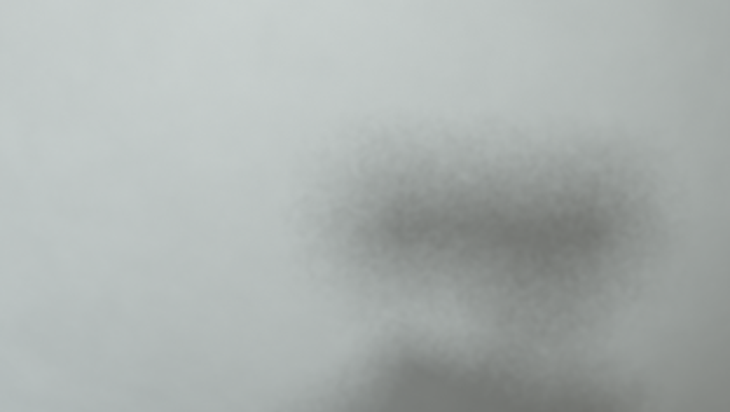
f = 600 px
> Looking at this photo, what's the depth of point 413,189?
Roughly 12.7 inches from the viewpoint.
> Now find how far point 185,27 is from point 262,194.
My estimate is 4 inches.
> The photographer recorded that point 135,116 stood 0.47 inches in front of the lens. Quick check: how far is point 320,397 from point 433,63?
I'd say 9.7 inches.
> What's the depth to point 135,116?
0.47 inches can't be right. It looks like about 11.7 inches.
